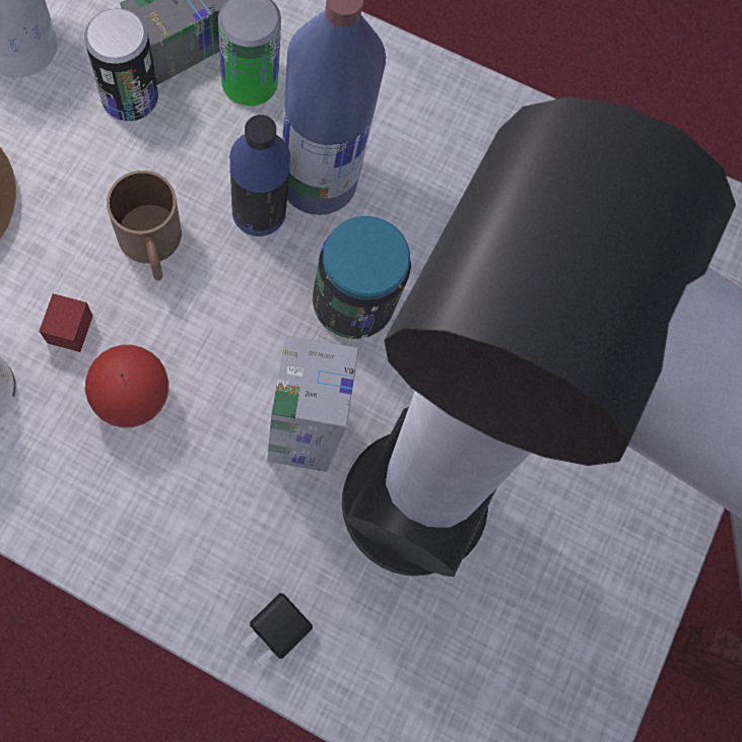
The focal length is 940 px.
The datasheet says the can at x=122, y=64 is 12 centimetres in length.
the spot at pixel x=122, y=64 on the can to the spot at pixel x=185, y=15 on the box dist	11 centimetres
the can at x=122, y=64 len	12 centimetres
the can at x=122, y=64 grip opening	6 centimetres
